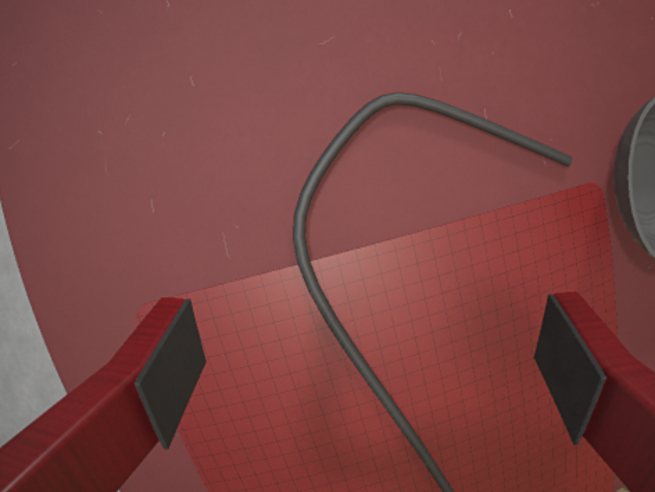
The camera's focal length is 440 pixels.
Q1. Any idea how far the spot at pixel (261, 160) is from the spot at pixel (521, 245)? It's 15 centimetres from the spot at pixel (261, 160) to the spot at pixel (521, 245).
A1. 15 centimetres

